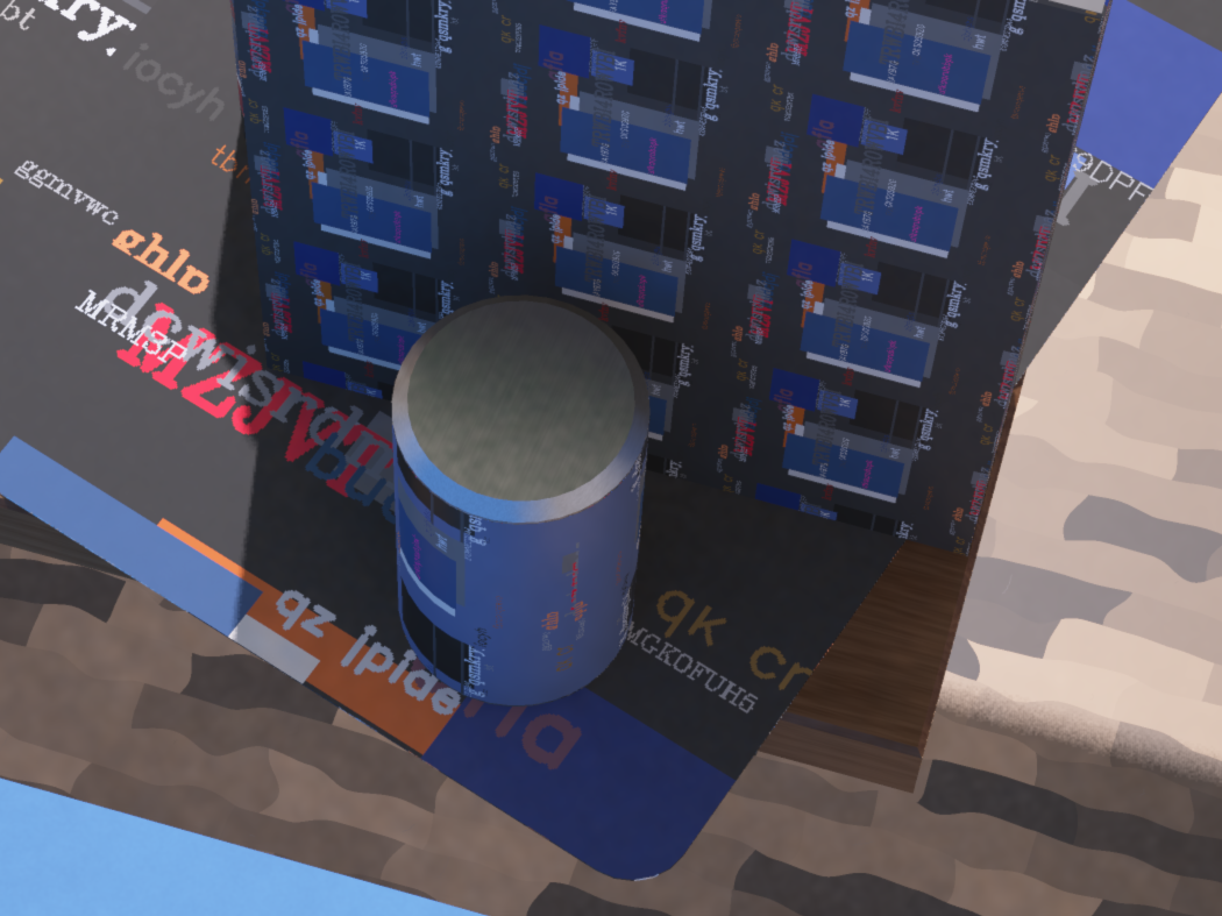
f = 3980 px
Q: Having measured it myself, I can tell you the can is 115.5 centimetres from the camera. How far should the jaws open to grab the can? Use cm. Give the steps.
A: Depth = 115.5 cm, as given
Endpoints: (395, 501), (641, 501)
Apparent size = 641 - 395 = 246 px
Actual size = depth · apparent size / focal length = 115.5 · 246 / 3980 = 7.1 cm
